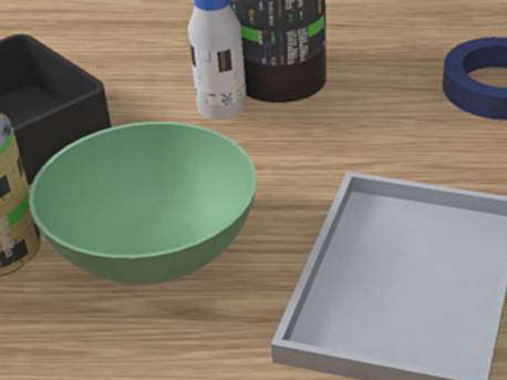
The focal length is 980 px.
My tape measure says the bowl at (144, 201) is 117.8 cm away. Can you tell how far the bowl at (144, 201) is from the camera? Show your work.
Distance = 117.8 cm (given)
No estimate is needed, so the answer is 117.8 cm.
